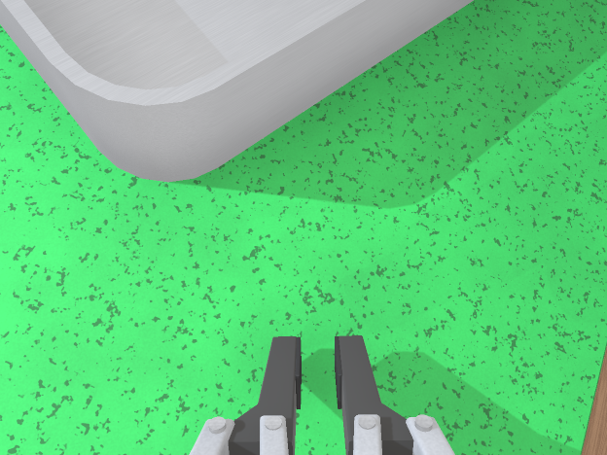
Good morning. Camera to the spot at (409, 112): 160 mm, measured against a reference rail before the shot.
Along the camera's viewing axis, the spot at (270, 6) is 162 mm out.
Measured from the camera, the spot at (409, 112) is 160 mm away.
